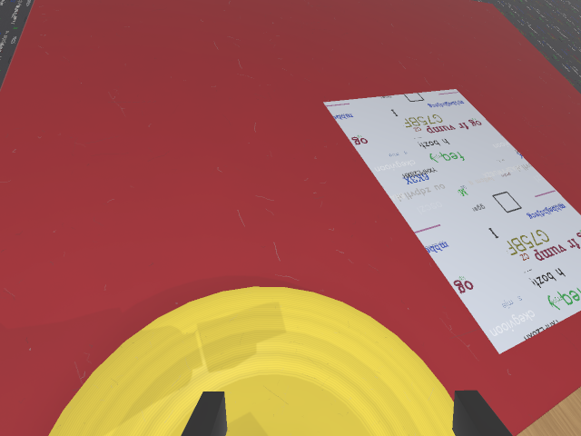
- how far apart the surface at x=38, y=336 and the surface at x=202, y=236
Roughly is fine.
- 0.12 m
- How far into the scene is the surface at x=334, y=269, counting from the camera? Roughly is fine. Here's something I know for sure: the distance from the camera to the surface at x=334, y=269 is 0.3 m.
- 0.3 m
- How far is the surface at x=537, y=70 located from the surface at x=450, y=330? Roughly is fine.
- 0.53 m
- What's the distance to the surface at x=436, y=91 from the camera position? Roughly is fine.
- 0.5 m
